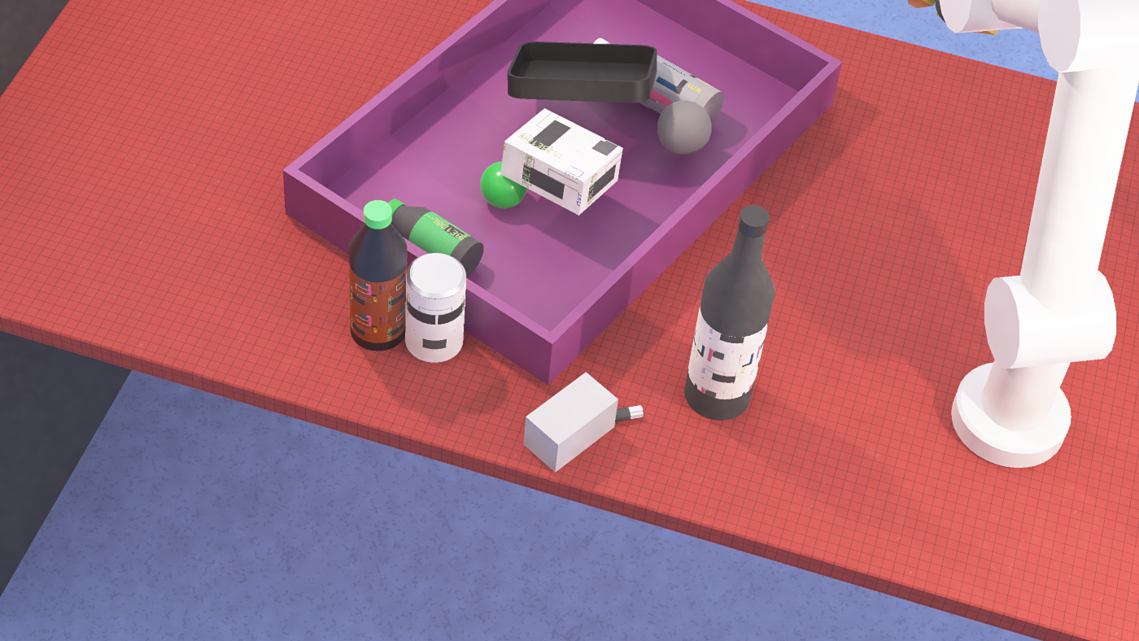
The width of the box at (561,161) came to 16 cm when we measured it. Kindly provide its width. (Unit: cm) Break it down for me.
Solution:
Real size = 16.0 cm (your figure)
Answer: 16.0 cm
